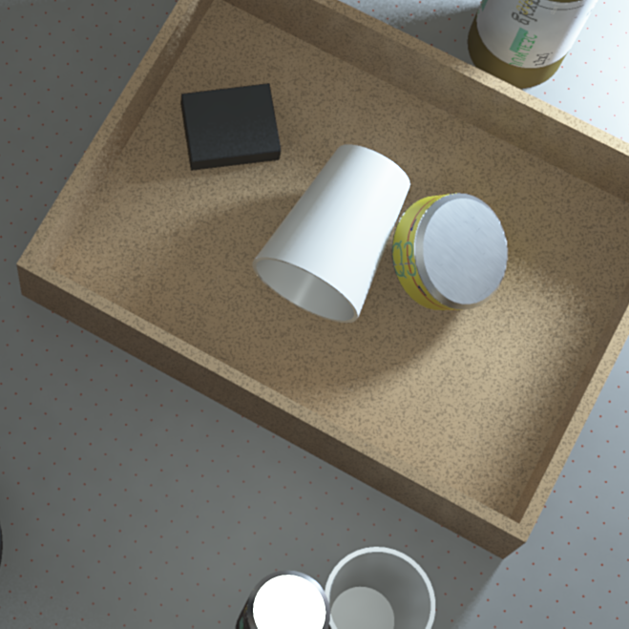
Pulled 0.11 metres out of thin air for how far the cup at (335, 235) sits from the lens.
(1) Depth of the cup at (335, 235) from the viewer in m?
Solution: Approx. 1.27 metres
